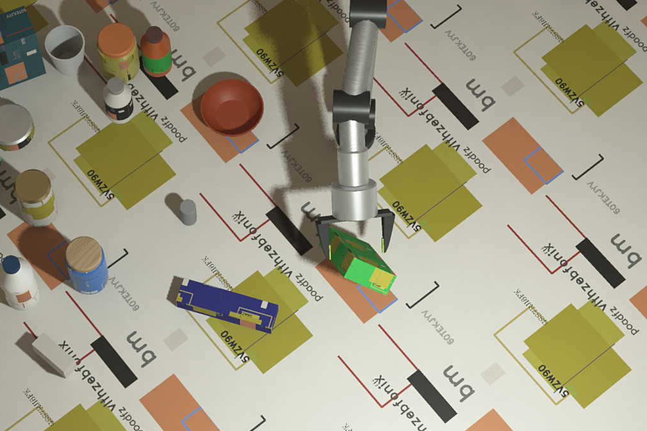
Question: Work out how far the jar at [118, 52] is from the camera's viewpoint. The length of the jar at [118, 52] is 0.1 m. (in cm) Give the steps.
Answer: Real span ~ 10.0 cm (your figure)
Edge pixels: (113, 22), (122, 79)
Span in pixels = sqrt((122 - 113)**2 + (79 - 22)**2) = 58 px
Focal length ~ 1750 px
Distance = focal length * real span / span in pixels = 1750 * 10.0 / 58 = 301.7 cm
